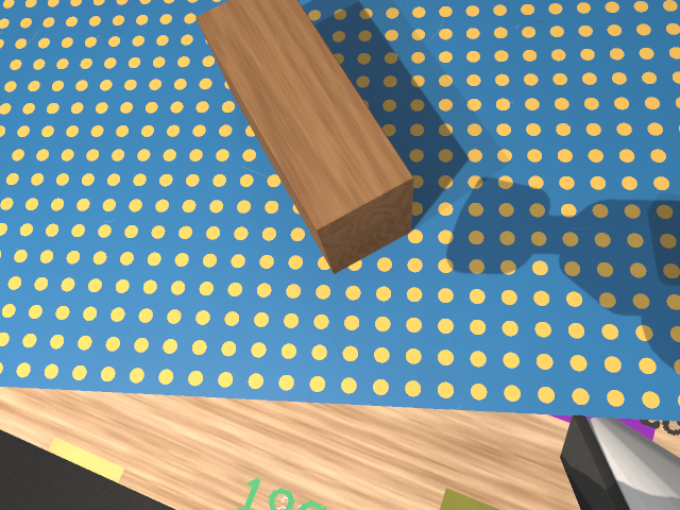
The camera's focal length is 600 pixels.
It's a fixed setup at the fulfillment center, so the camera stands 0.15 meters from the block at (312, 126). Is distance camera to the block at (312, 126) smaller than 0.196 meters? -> Yes.
